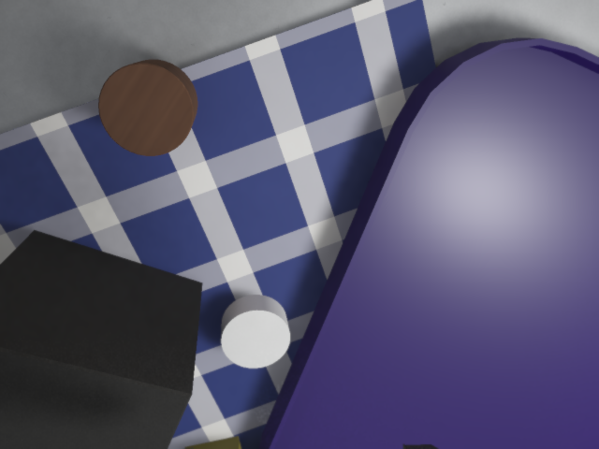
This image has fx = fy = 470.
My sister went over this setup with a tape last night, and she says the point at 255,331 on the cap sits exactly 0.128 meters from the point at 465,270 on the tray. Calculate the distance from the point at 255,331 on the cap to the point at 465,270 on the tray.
0.128 meters
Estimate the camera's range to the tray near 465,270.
0.278 meters
